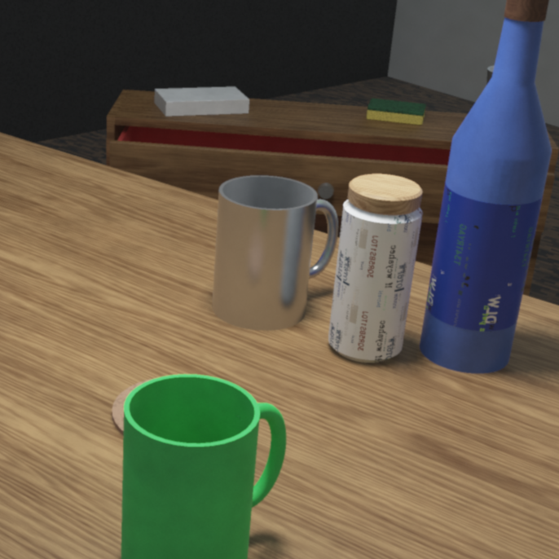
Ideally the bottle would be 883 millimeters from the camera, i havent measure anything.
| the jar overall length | 156 millimeters |
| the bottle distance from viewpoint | 830 millimeters |
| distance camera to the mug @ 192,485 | 593 millimeters |
